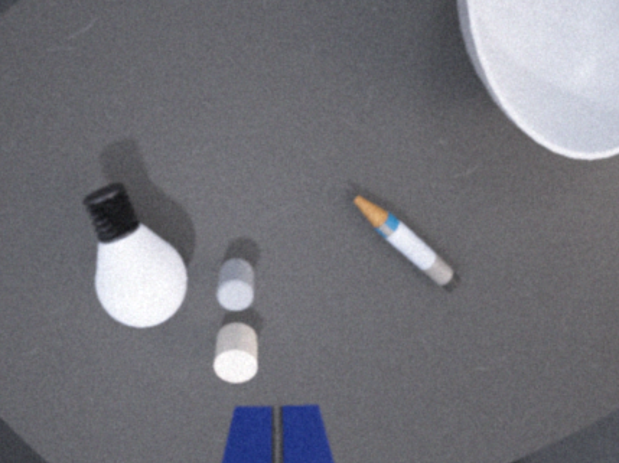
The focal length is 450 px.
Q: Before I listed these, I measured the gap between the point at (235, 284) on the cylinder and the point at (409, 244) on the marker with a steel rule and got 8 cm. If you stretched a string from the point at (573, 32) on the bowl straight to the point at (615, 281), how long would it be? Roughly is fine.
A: 16 cm
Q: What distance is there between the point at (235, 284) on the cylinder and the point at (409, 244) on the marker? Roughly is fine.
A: 8 cm
